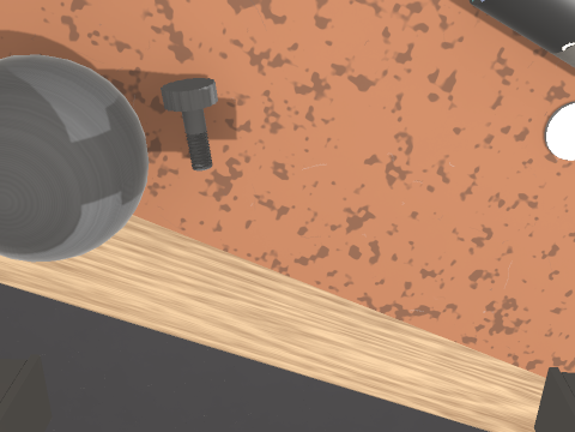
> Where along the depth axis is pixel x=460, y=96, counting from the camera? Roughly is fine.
23 centimetres
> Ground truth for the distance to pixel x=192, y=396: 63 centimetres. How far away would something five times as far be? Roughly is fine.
315 centimetres
